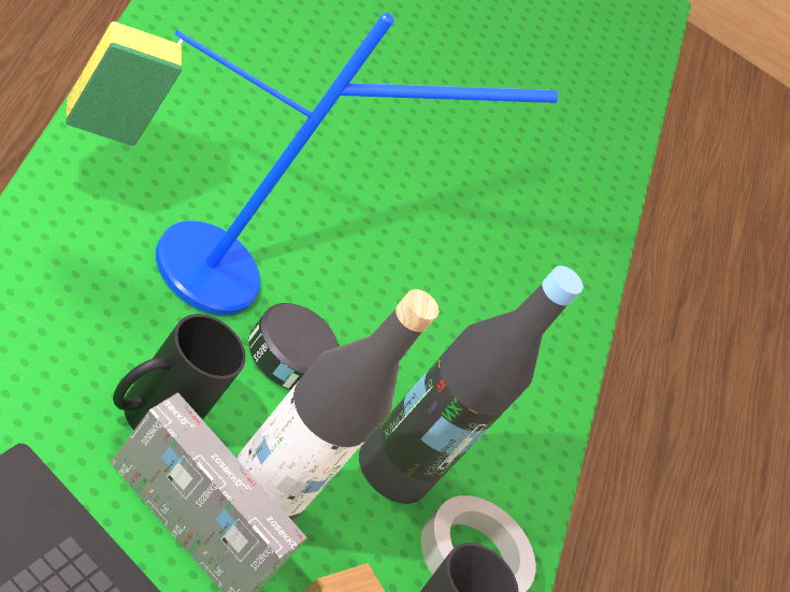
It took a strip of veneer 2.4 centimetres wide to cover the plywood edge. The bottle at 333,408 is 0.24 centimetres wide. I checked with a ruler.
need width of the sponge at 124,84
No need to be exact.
7 centimetres
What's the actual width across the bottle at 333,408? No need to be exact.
I think there's been a mix-up: it looks like 7 centimetres, not 0.24 centimetres.
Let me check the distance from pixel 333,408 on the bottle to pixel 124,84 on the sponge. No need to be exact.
34 centimetres
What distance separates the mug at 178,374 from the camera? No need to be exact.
172 centimetres
